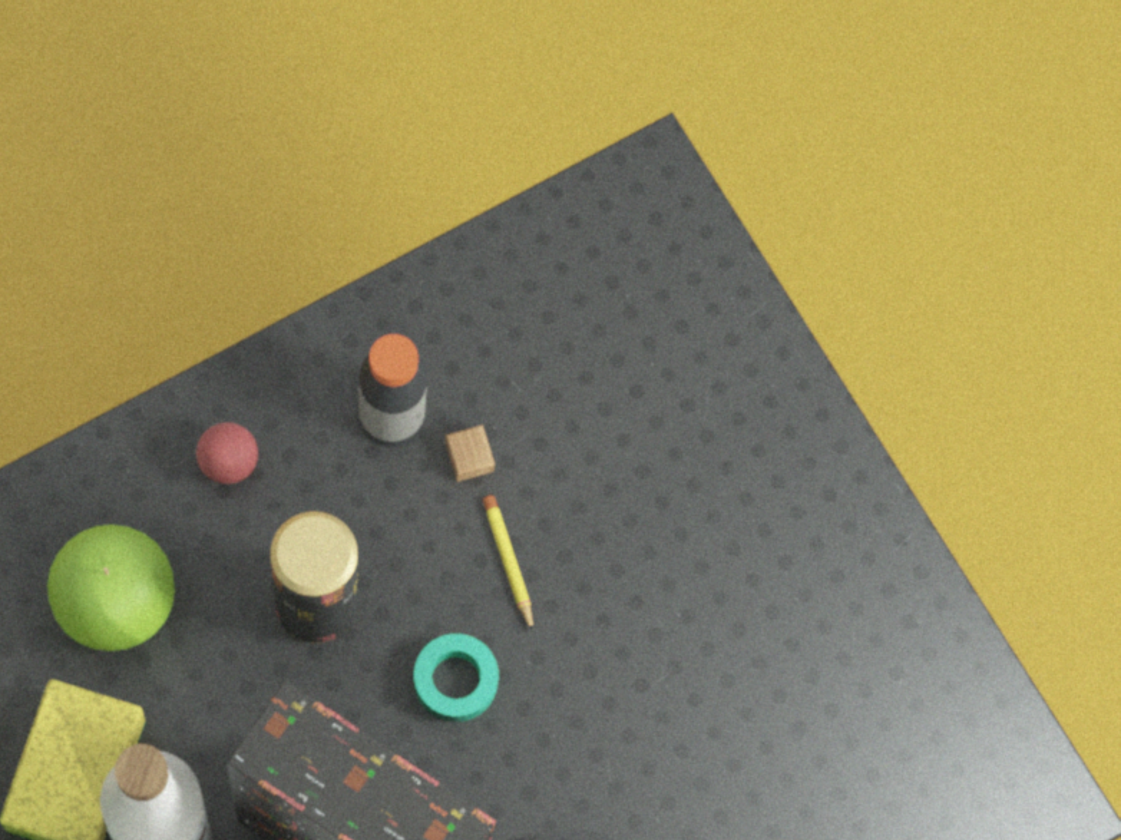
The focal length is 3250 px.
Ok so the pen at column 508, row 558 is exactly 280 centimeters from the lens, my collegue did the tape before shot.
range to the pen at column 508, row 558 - 280 centimeters.
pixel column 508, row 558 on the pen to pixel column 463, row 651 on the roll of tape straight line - 10 centimeters.
